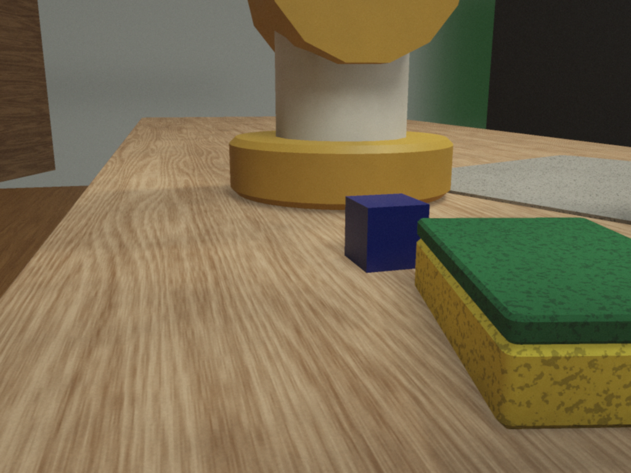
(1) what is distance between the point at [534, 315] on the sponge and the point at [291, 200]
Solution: Around 21.9 centimetres
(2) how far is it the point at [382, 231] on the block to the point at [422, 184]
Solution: Around 12.1 centimetres
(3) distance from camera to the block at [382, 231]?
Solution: Around 21.3 centimetres
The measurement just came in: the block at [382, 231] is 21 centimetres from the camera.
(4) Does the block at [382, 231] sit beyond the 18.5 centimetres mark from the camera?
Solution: Yes
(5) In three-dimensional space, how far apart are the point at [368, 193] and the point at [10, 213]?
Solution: Around 350.2 centimetres
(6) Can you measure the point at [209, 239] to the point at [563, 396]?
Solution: Around 17.7 centimetres
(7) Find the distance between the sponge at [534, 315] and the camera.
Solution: Around 10.8 centimetres
